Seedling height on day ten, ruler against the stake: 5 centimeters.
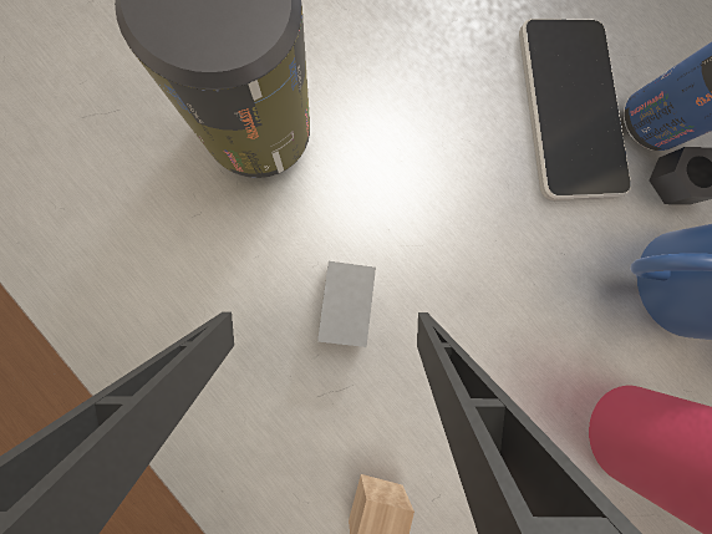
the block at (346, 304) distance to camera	22 centimeters
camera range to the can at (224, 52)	13 centimeters
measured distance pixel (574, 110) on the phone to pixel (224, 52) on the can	26 centimeters
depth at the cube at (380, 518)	20 centimeters
